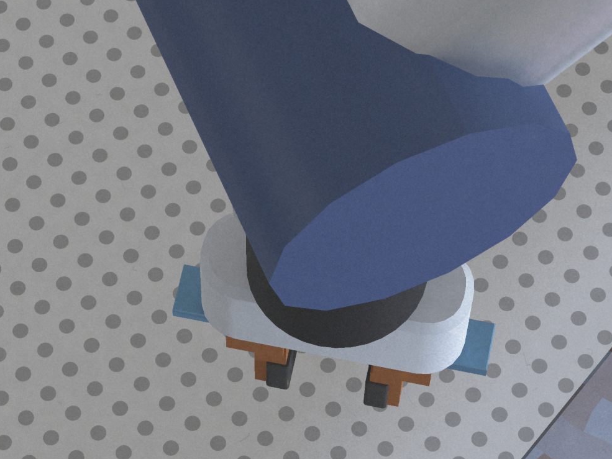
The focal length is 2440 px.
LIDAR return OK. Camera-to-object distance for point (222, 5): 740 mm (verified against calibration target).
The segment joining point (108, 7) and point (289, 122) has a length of 1737 mm.
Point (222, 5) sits 740 mm from the camera.
